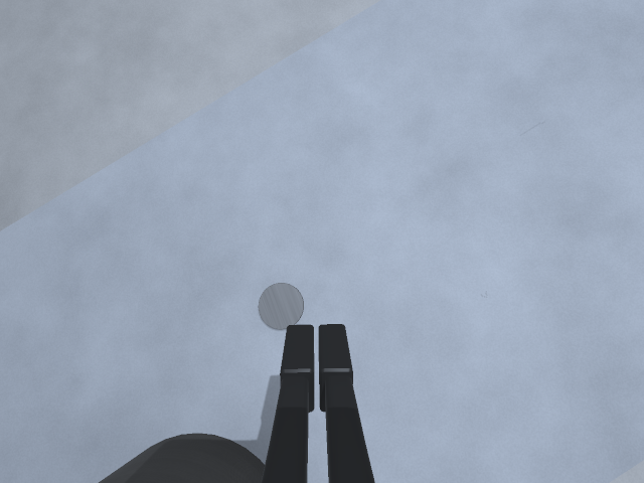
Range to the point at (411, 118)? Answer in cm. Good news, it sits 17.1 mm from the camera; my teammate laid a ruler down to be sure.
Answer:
Roughly 17.1 cm. The 17.1 mm figure must have the wrong number or unit.
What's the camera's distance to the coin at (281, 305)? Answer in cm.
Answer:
About 15.7 cm.
